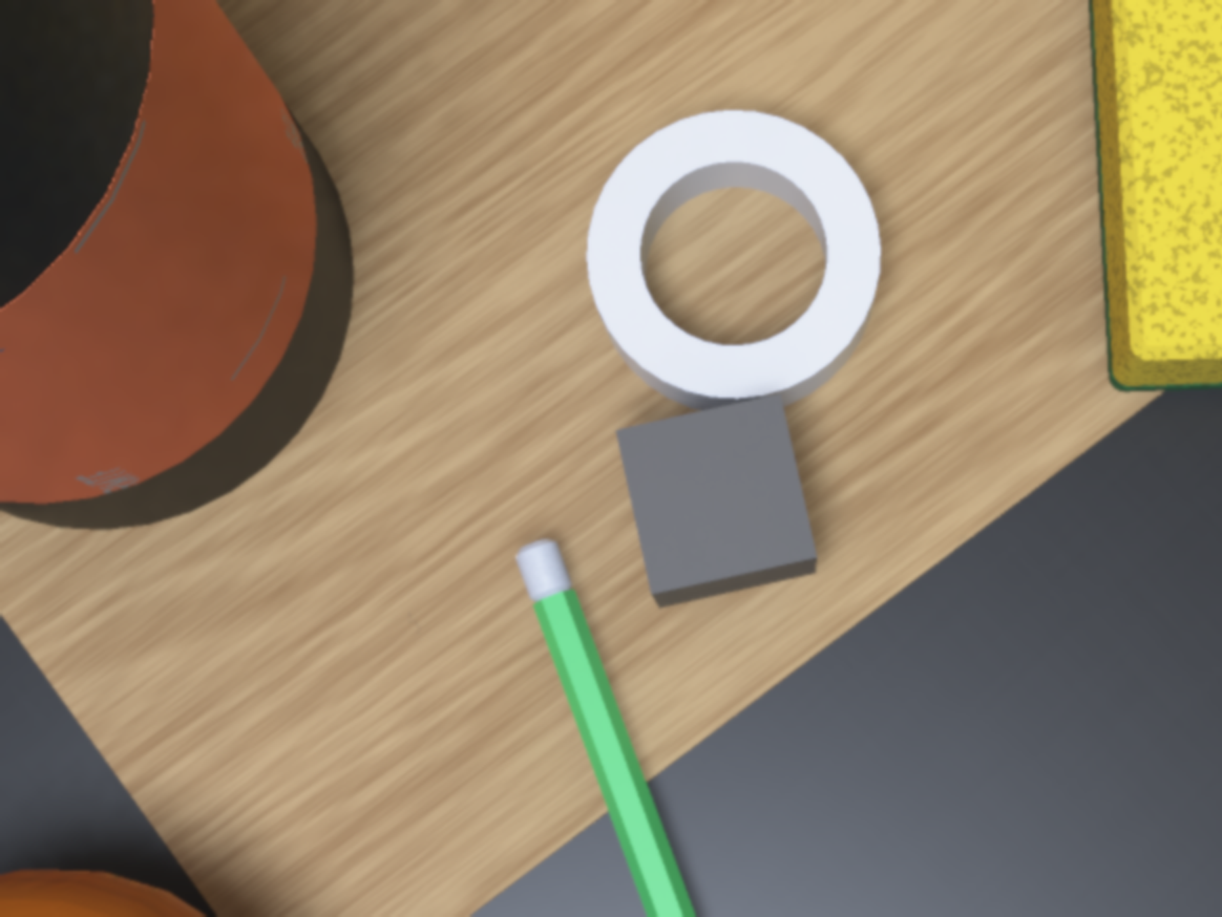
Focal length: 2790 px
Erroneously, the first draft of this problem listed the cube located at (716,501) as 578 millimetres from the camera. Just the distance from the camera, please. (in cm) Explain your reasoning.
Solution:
Physical span ≈ 2.7 cm
Opposite edges: (636, 519), (798, 483)
Apparent span = √((798 − 636)² + (519 − 483)²) = 166 px
Distance from the camera = focal length × physical span ÷ apparent span = 2790 × 2.7 ÷ 166 = 45.4 cm
